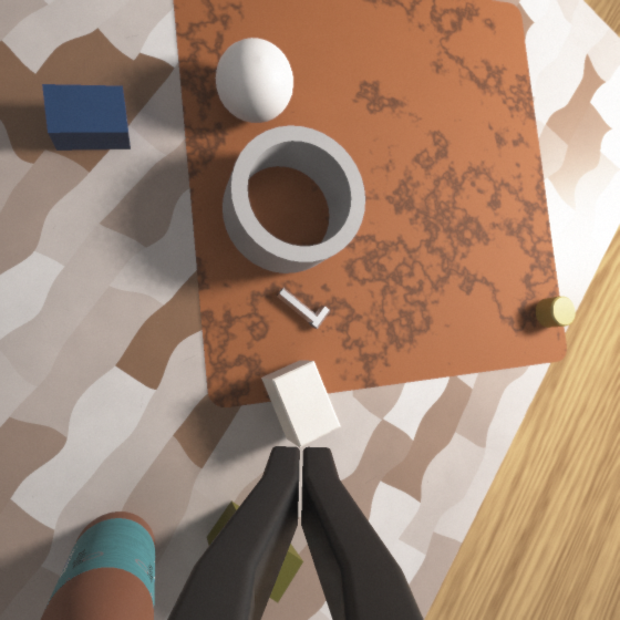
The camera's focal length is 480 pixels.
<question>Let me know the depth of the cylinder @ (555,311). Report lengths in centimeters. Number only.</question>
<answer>42.9</answer>
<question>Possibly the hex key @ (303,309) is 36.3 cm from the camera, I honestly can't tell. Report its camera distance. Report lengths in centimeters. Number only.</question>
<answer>37.4</answer>
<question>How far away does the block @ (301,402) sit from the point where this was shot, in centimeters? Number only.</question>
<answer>33.5</answer>
